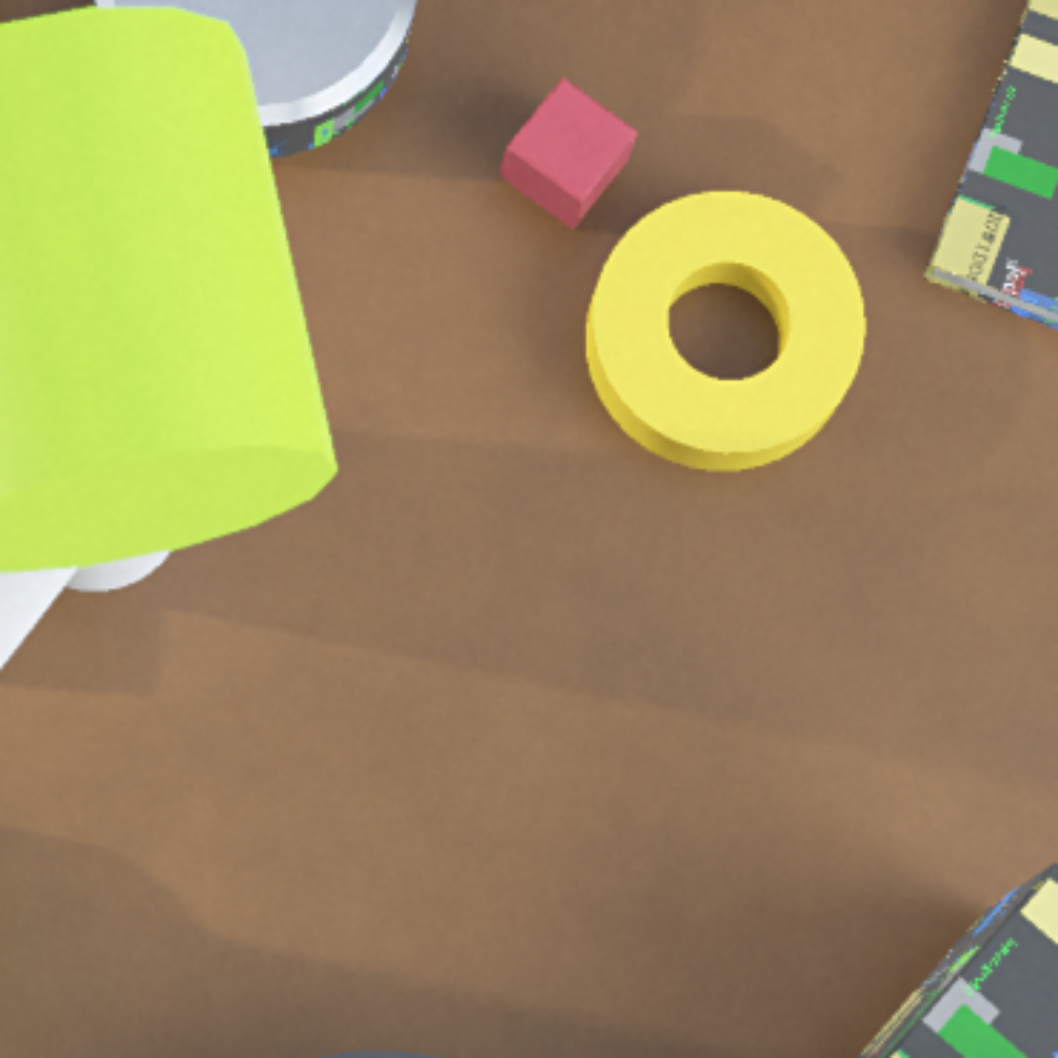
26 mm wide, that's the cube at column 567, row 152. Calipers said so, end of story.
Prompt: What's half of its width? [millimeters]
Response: That would be 13 mm.

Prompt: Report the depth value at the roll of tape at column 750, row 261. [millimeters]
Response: 1035 mm.

